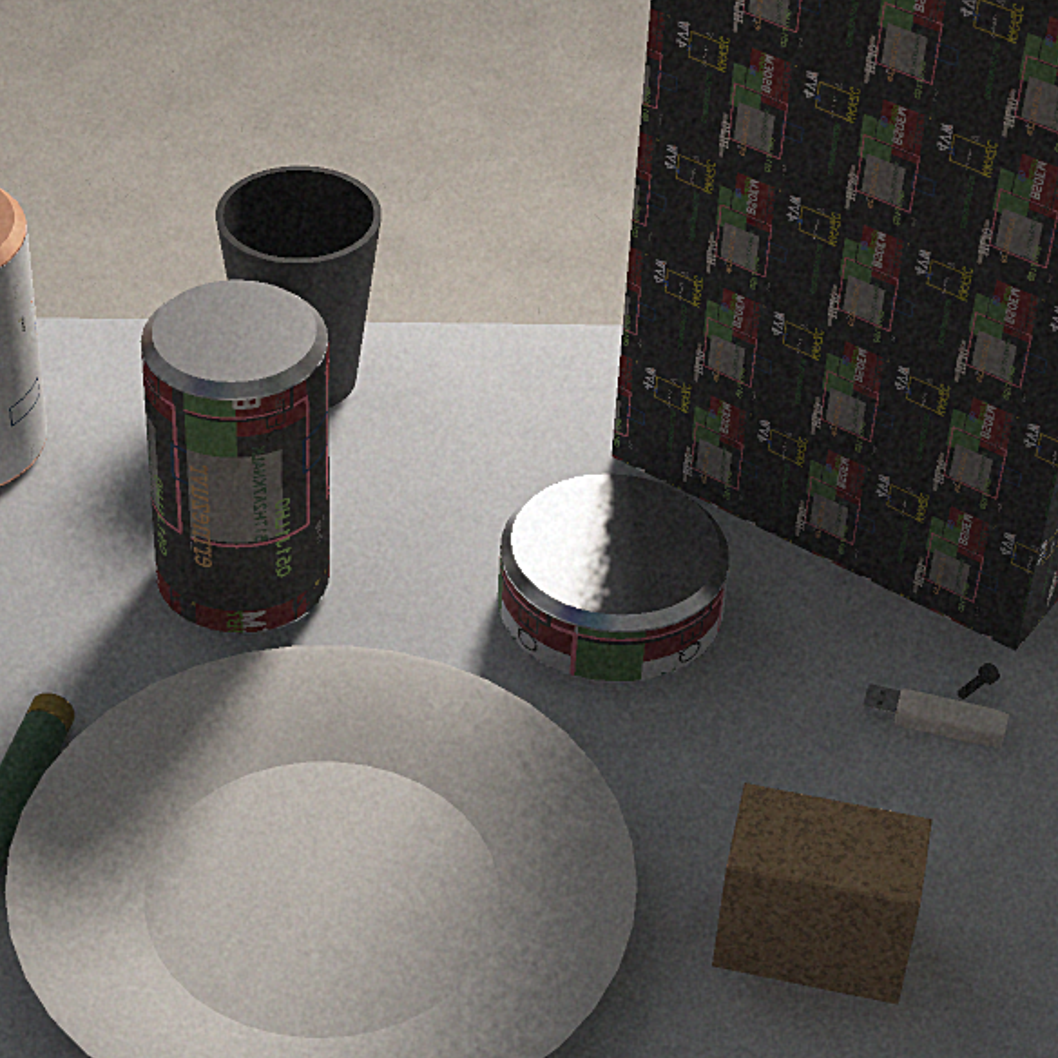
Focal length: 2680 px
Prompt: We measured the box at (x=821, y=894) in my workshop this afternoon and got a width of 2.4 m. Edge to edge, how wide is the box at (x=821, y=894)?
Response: I think there's been a mix-up: it looks like 2.4 inches, not 2.4 m.

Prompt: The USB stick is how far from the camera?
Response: 37.9 inches

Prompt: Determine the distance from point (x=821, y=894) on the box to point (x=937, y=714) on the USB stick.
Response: 5.3 inches

